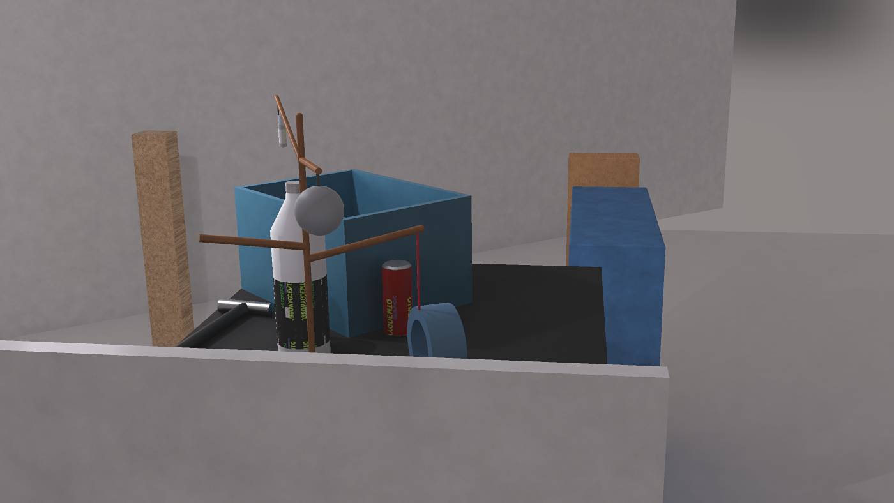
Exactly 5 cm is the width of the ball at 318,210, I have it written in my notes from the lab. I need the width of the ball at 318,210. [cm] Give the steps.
Actual size ≈ 5.0 cm (your figure)
No estimate is needed, so the answer is 5.0 cm.
